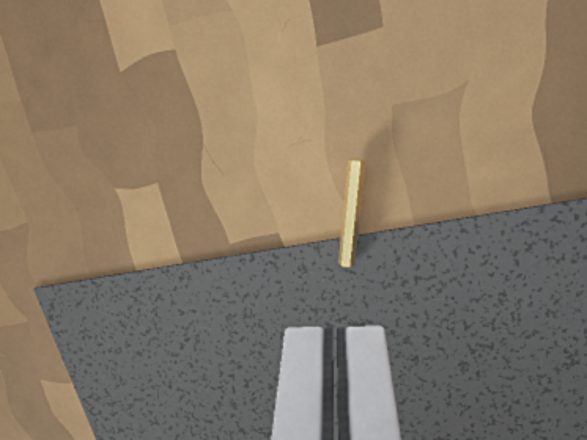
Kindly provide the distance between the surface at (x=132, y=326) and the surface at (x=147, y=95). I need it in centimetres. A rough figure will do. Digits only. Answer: 15
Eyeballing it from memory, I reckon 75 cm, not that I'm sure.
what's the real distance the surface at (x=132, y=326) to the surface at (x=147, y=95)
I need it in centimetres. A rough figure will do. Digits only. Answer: 15
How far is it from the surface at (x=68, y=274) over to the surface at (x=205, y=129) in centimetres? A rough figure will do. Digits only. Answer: 15
